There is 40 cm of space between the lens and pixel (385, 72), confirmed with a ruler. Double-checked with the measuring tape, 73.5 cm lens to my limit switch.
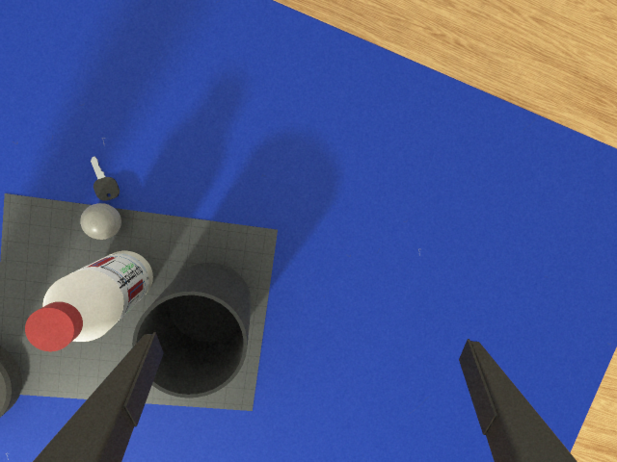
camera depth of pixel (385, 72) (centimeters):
40
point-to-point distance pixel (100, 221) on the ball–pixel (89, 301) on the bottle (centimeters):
10
